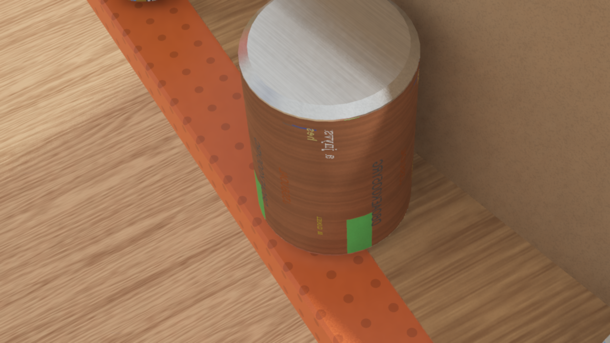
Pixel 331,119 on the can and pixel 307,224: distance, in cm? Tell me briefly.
~7.9 cm
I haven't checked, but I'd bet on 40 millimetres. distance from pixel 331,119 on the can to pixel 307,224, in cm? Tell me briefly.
About 7.9 cm.
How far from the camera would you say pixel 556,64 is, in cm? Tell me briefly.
Approximately 39.7 cm.
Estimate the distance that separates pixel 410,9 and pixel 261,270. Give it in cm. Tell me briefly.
Roughly 105.5 cm in a straight line.
